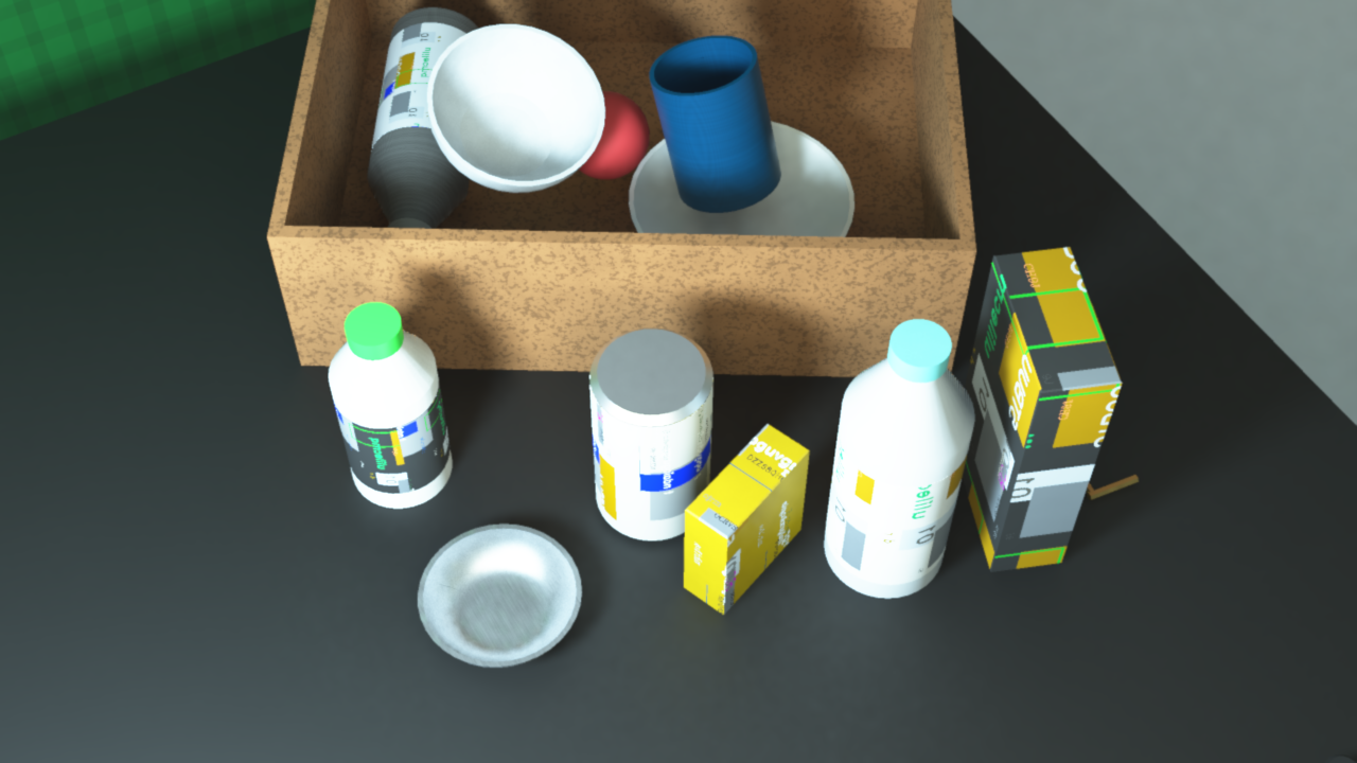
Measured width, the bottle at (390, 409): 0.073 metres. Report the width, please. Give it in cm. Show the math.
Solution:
Real span = 7.3 cm (given)
No estimate is needed, so the answer is 7.3 cm.
